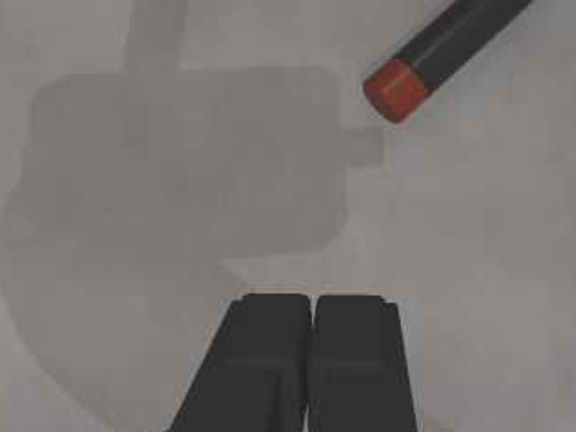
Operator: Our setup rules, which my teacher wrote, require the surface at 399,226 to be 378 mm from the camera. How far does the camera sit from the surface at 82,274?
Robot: 235 mm
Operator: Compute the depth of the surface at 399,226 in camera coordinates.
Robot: 248 mm
